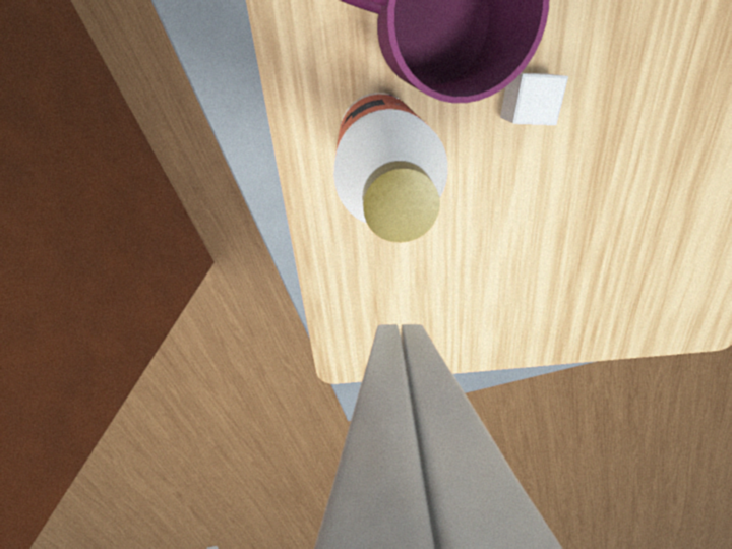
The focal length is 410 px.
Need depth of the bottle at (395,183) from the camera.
15.3 cm
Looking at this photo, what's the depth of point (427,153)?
17.9 cm
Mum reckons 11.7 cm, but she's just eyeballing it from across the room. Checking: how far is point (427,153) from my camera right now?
17.9 cm
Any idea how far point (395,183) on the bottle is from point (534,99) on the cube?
16.3 cm
